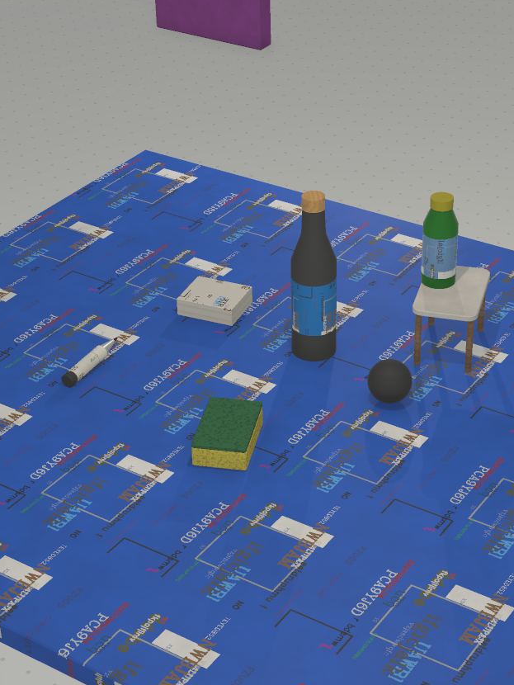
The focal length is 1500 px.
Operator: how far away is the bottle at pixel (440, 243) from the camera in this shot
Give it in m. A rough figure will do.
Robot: 1.9m
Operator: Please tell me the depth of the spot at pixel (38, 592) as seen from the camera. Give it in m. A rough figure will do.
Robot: 1.6m
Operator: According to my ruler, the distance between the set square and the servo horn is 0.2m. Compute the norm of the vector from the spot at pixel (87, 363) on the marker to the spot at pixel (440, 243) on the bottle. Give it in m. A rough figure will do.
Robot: 0.5m
